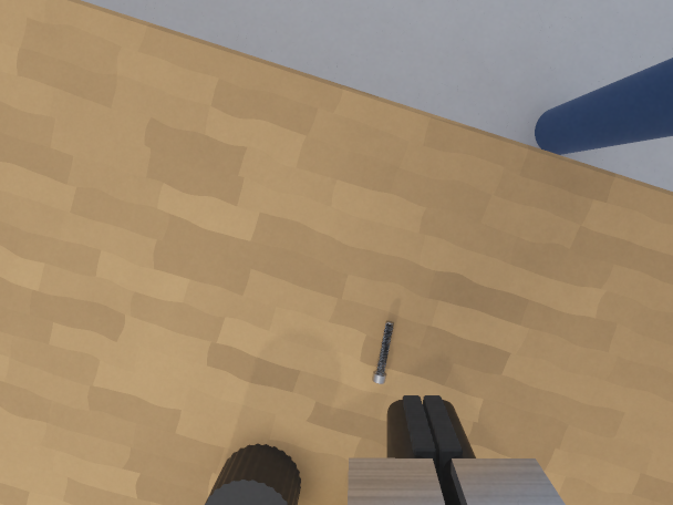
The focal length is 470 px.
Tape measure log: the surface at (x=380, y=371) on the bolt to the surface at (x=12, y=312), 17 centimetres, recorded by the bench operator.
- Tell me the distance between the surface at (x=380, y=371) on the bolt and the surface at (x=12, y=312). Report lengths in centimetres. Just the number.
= 17
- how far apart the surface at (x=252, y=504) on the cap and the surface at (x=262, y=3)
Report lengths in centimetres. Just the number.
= 92.8
